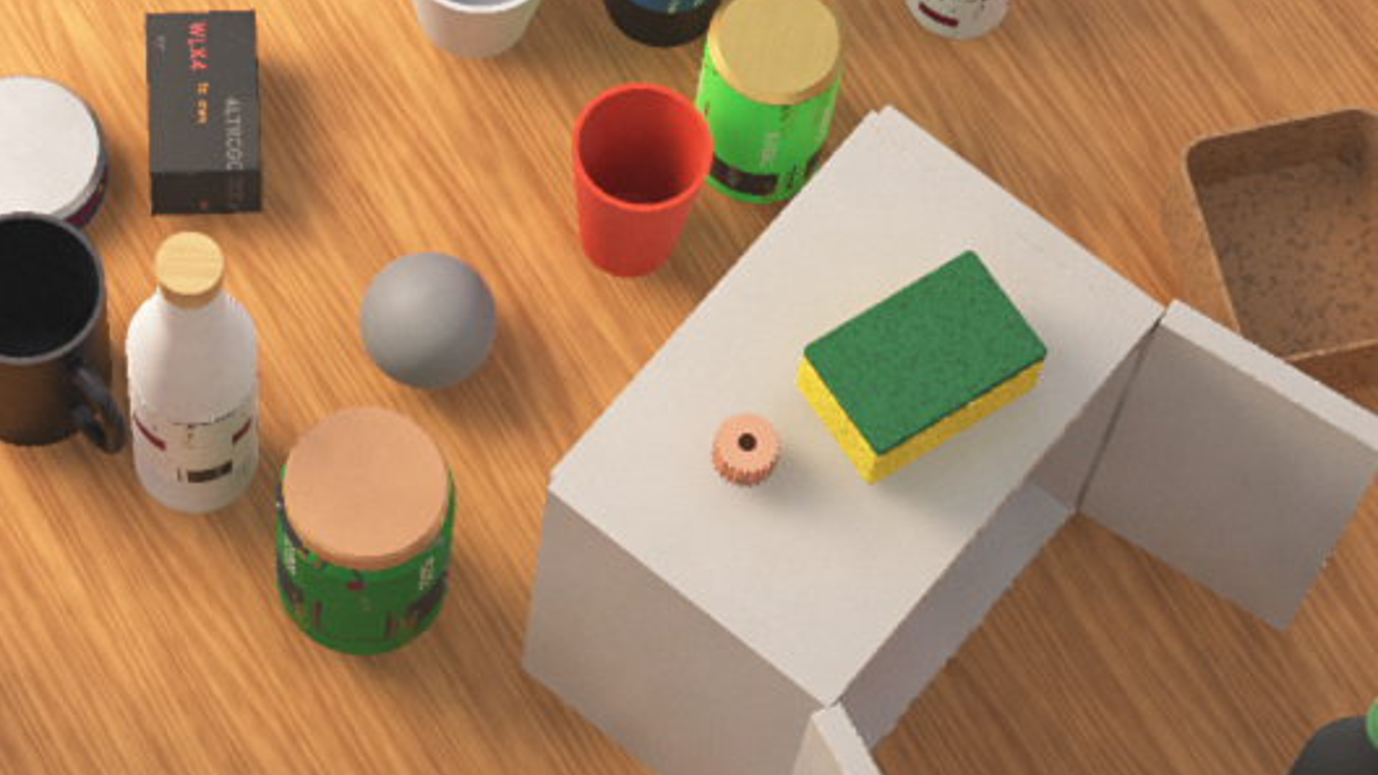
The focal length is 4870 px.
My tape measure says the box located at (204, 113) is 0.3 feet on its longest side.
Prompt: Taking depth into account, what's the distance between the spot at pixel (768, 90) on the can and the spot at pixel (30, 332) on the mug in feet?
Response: around 1.2 feet

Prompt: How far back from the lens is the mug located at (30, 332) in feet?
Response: around 7.2 feet

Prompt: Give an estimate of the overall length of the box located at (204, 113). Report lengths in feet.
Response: 0.3 feet

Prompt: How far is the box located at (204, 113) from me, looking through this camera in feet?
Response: around 7.2 feet

